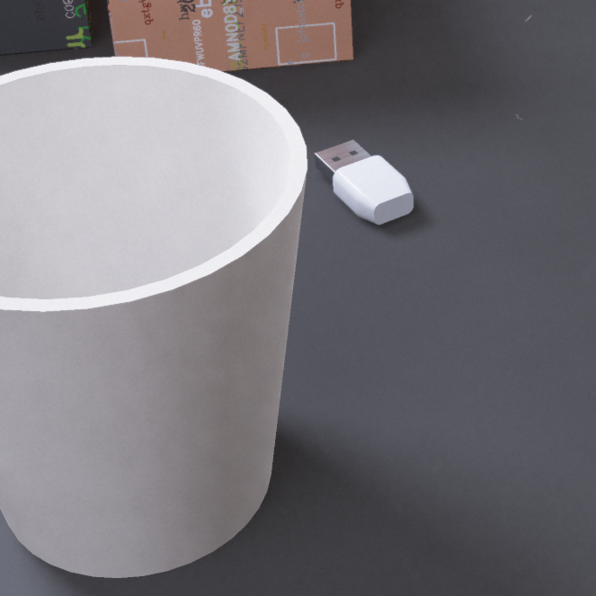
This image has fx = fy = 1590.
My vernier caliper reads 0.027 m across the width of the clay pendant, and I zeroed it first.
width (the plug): 0.016 m
